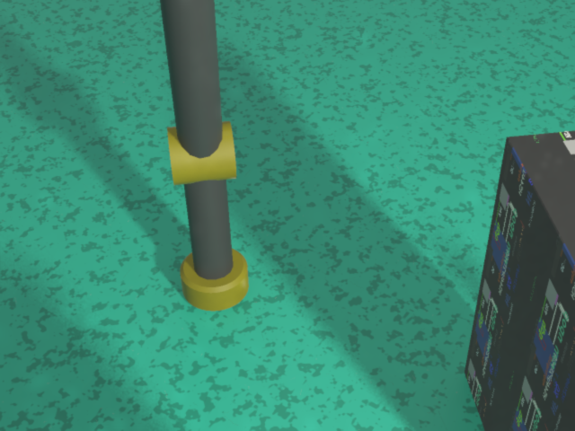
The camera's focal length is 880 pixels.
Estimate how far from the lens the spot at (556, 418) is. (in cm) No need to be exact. 62cm
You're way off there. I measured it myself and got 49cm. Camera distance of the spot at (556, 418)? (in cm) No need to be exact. 49cm
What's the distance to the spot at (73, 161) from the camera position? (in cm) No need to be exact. 88cm
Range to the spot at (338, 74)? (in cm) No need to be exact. 99cm
